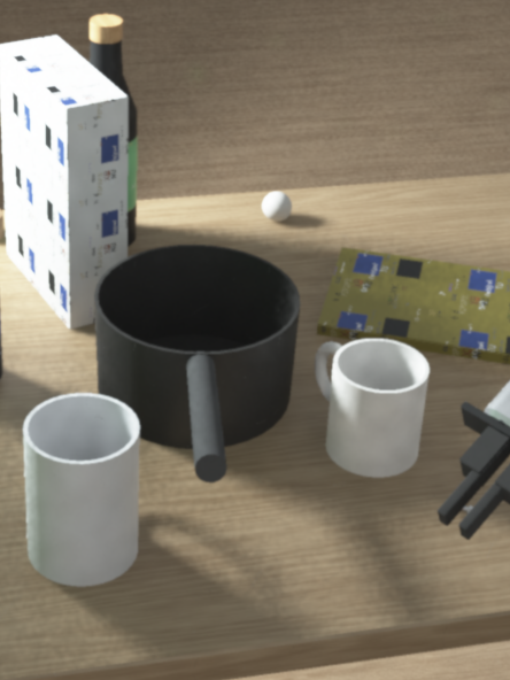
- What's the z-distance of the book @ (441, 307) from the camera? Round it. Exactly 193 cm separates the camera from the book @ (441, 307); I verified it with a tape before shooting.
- 193 cm
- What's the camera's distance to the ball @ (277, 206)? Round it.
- ~210 cm
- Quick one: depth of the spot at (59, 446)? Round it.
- ~152 cm
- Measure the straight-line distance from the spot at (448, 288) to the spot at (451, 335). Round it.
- ~11 cm
